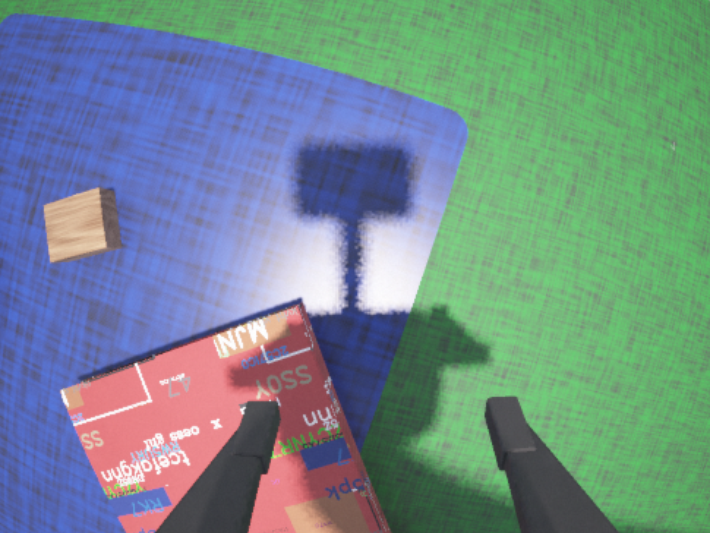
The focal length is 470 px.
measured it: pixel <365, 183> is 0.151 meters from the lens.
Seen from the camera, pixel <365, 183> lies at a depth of 0.151 meters.
